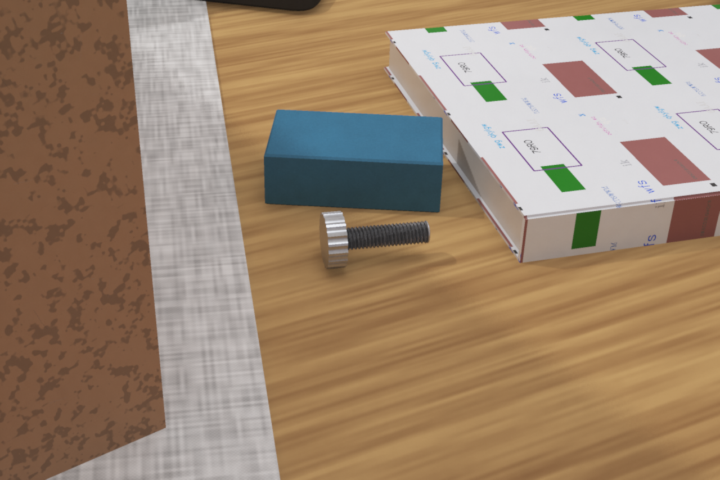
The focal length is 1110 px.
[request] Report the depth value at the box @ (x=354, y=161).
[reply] Approximately 40 cm
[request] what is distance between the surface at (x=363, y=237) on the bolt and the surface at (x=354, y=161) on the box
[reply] Approximately 3.8 cm
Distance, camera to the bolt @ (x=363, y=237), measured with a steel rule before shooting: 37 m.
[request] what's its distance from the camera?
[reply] 37 m can't be right. It looks like about 37.3 cm.
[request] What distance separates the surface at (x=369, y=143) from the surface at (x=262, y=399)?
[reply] Approximately 12.7 cm
